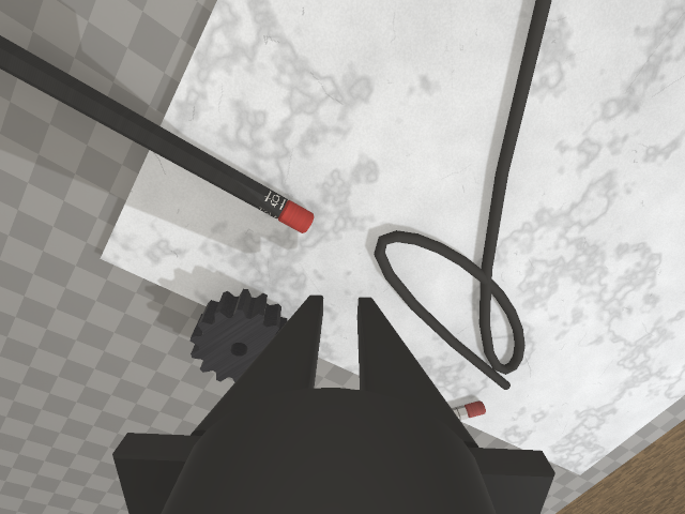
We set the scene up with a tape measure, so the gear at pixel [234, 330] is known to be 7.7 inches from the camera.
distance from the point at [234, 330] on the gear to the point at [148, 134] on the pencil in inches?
4.3 inches
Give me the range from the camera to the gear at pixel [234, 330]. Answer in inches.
7.7 inches
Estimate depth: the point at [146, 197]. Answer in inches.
7.2 inches
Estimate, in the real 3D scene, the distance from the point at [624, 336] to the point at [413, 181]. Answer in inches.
8.4 inches
